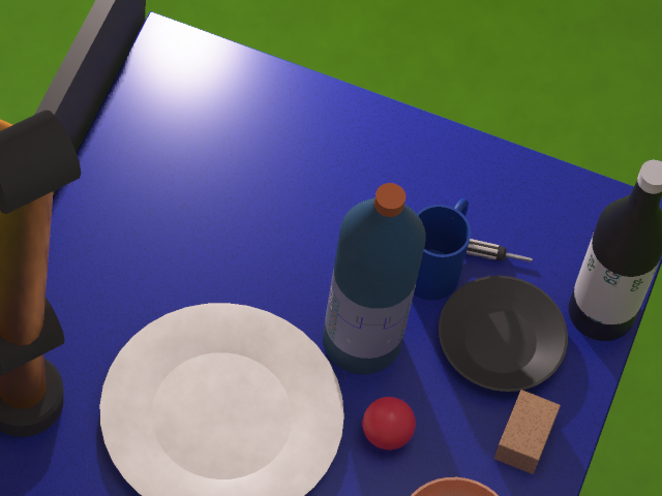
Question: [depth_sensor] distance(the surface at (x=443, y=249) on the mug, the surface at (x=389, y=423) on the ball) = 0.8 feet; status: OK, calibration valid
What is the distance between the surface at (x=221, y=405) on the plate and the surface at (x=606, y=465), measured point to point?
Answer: About 3.5 feet.

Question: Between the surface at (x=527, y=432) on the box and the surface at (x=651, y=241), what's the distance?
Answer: About 0.8 feet.

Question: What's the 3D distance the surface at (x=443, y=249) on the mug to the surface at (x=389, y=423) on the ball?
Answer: 0.8 feet.

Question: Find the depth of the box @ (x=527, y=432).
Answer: About 8 feet.

